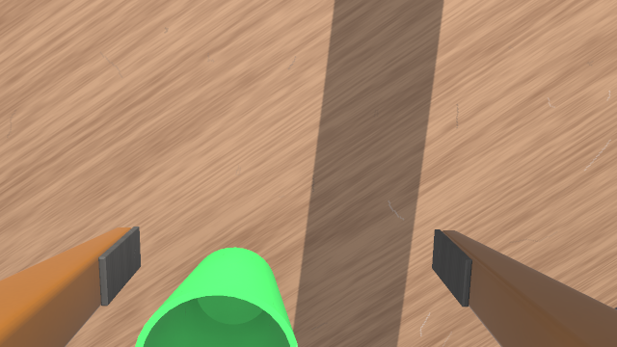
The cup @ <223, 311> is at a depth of 27 centimeters.
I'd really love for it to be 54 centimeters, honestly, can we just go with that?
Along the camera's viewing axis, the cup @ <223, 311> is 27 centimeters out.
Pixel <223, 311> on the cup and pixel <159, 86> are 13 centimeters apart.
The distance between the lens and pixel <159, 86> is 25 centimeters.
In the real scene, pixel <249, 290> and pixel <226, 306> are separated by 8 centimeters, point to point.
